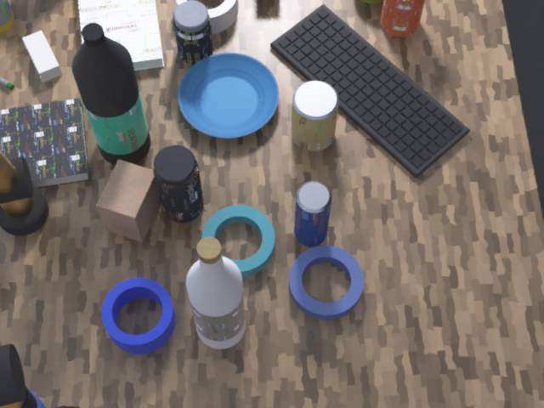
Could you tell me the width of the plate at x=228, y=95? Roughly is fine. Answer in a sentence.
It measures about 17 centimetres.
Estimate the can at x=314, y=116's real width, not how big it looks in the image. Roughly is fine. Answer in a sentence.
I'd estimate 7 centimetres.
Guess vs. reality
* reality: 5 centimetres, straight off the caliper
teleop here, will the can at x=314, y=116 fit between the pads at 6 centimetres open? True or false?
True.
